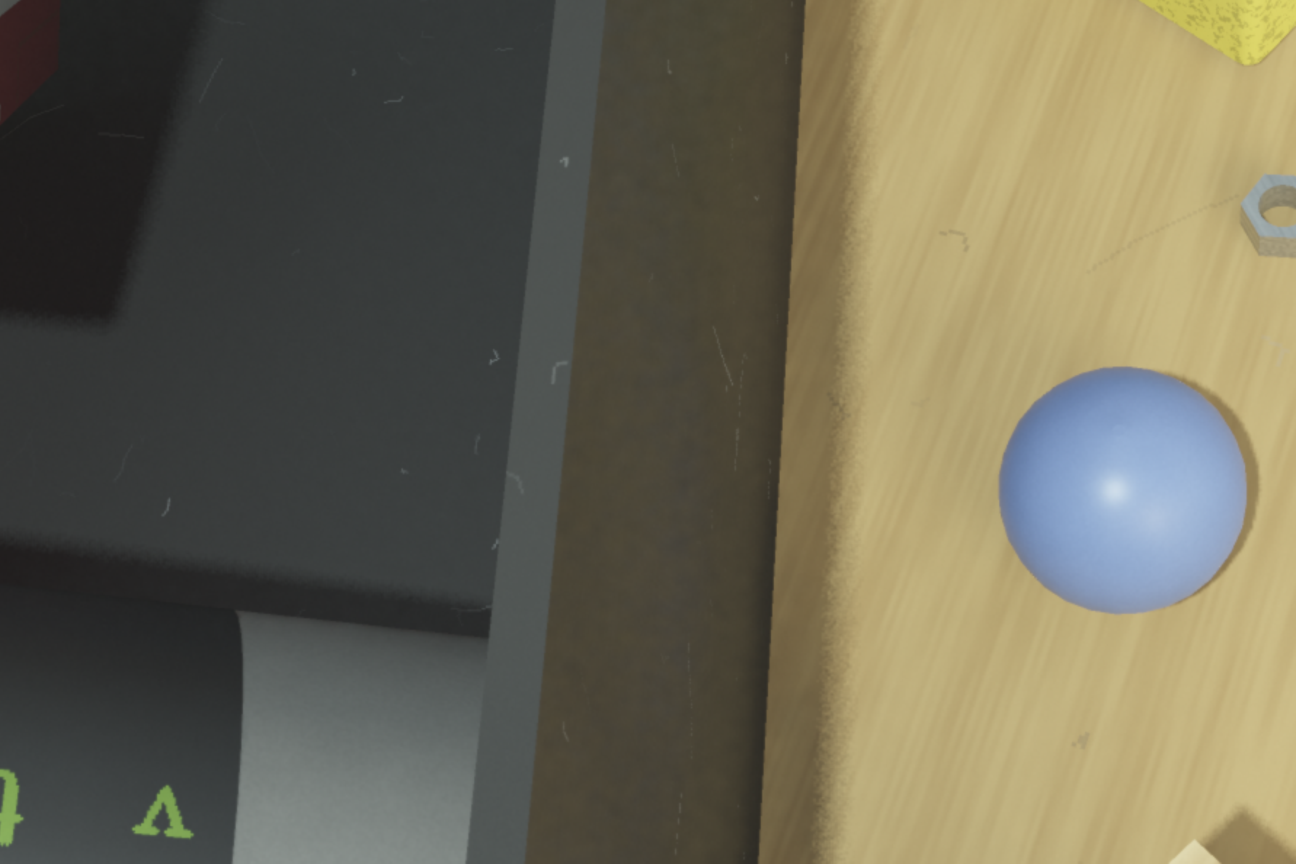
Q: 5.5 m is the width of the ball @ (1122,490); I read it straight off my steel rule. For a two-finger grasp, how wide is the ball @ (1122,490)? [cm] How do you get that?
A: 5.5 m can't be right, so I'll go by the picture.
Depth ≈ 49.7 cm
Edge pixels: (1000, 490), (1245, 490)
Apparent size = 1245 − 1000 = 245 px
Focal length ≈ 3150 px
Physical size = depth × apparent size / focal length = 49.7 × 245 / 3150 = 3.9 cm
